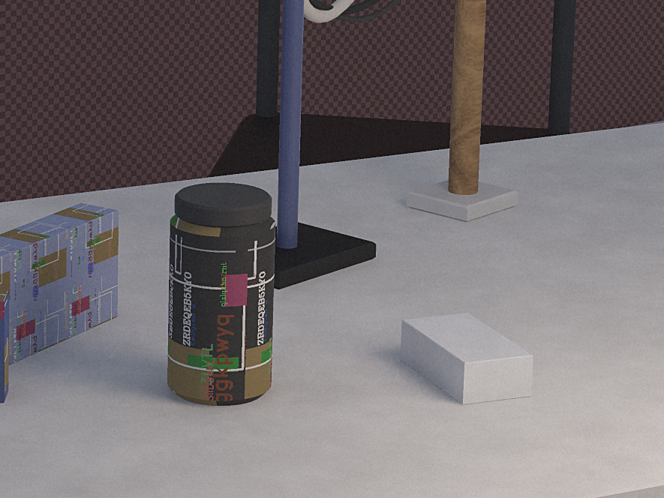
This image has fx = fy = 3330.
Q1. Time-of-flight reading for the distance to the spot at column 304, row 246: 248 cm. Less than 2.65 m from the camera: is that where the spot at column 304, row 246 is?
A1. yep

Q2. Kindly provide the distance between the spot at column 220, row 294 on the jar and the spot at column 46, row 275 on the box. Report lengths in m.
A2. 0.17

